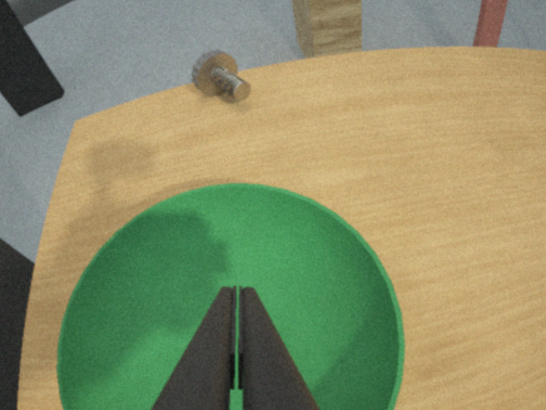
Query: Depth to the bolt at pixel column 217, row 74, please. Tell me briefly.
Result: It's roughly 319 millimeters from the lens.
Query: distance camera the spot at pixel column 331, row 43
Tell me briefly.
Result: Looks like 1284 millimeters.
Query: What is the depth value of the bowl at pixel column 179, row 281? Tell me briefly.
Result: The bowl at pixel column 179, row 281 sits about 222 millimeters away.
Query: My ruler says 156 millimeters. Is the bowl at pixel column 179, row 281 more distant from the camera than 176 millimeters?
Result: No
